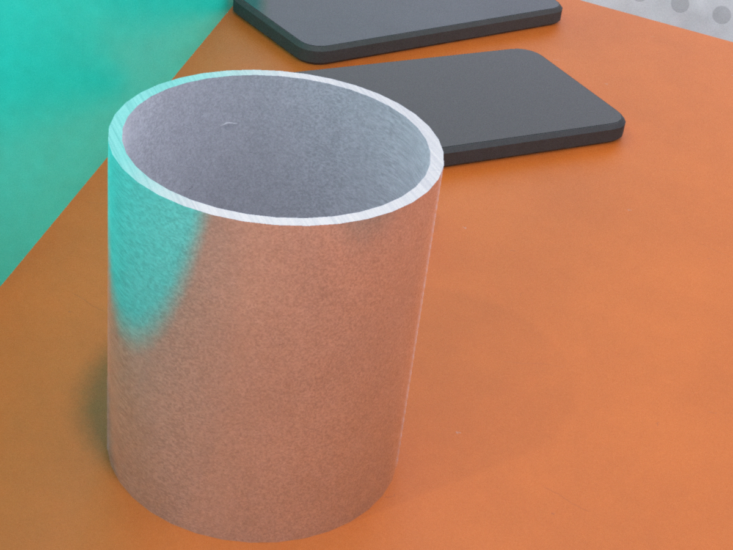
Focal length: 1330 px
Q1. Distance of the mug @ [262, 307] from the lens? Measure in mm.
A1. 278

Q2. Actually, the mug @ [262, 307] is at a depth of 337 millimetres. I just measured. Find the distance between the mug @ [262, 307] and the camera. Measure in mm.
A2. 337

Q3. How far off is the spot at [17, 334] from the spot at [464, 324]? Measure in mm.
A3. 158

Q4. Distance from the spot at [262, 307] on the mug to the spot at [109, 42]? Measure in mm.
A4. 238

